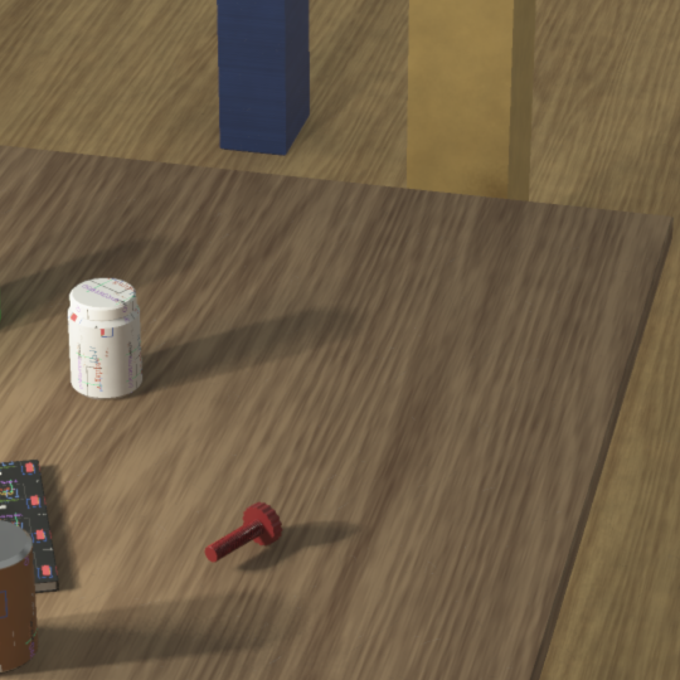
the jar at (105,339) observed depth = 2.77 m.
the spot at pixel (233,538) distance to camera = 2.55 m.
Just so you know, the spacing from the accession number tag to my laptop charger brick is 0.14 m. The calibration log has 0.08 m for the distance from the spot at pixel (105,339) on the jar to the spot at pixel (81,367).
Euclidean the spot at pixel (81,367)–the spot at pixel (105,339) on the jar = 0.08 m.
